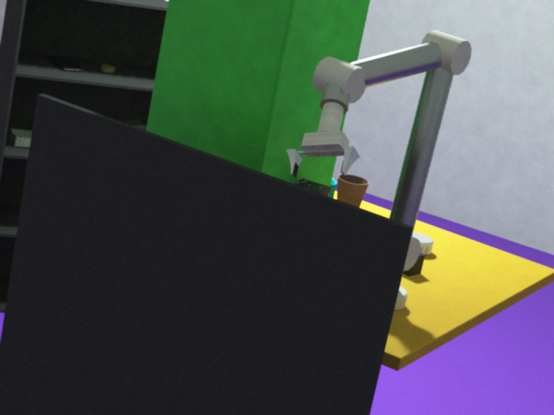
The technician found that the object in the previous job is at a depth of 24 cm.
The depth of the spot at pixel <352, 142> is 695 cm.
